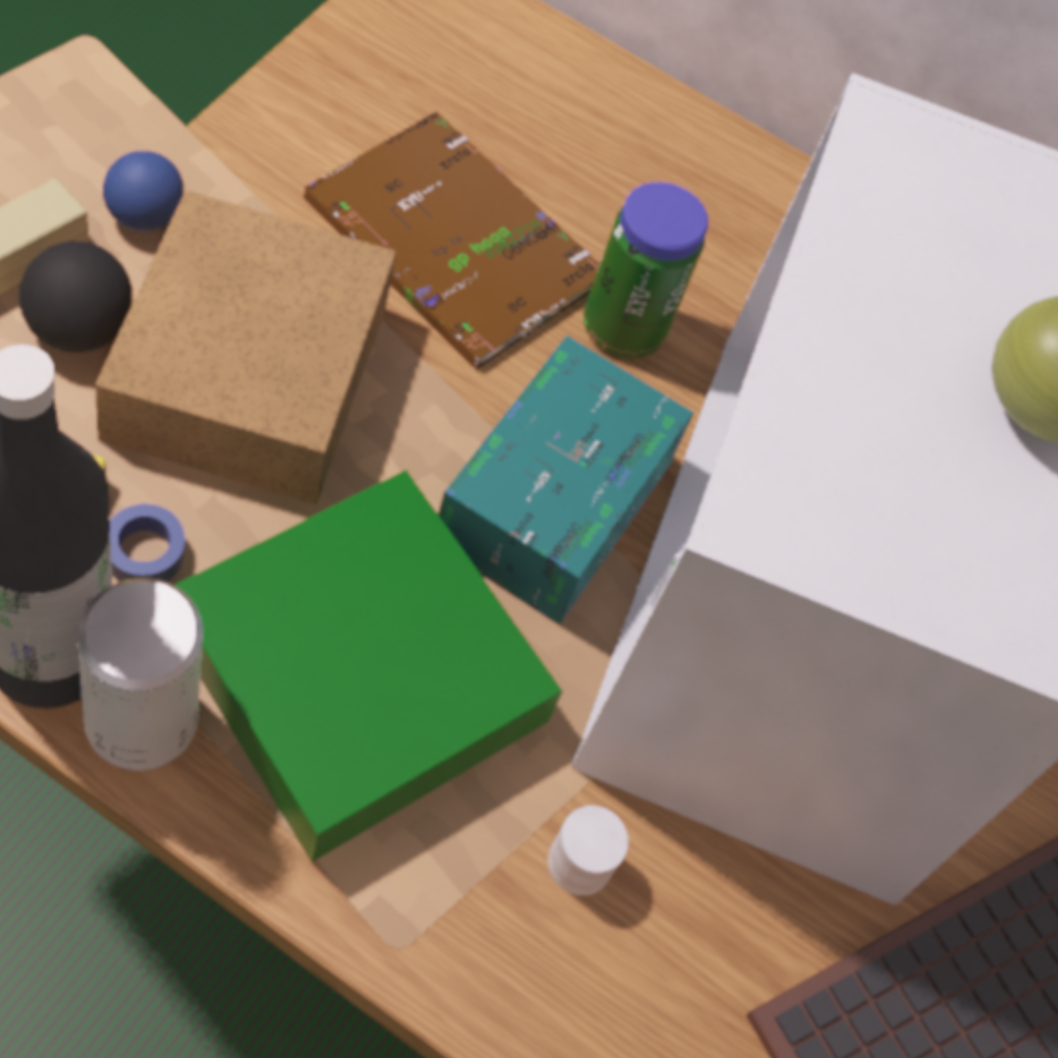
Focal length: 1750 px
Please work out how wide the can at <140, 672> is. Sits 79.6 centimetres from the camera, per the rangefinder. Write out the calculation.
Depth = 79.6 cm, as given
Endpoints: (81, 673), (199, 673)
Span in the image = 199 - 81 = 118 px
True span = depth * span in the image / focal length = 79.6 * 118 / 1750 = 5.4 cm
